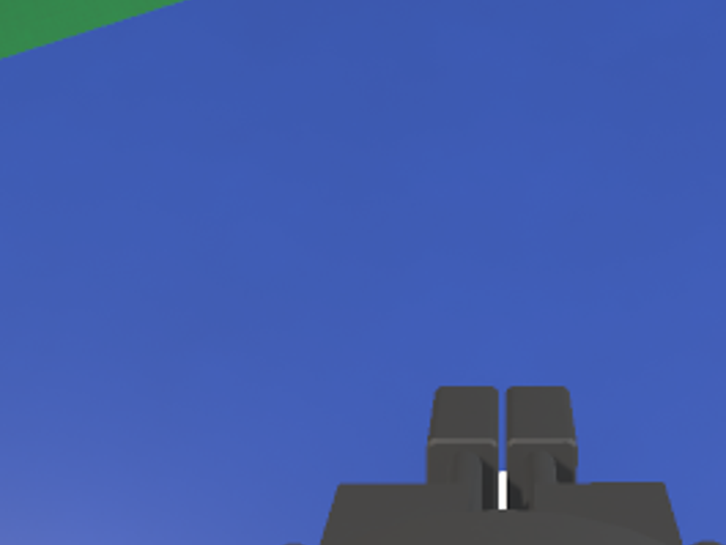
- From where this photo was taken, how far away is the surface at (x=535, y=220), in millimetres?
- 352 mm.
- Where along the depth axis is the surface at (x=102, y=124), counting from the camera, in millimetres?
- 382 mm.
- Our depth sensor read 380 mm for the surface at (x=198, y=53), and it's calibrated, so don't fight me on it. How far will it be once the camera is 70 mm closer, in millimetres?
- 310 mm.
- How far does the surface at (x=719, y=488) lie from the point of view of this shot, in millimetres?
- 290 mm.
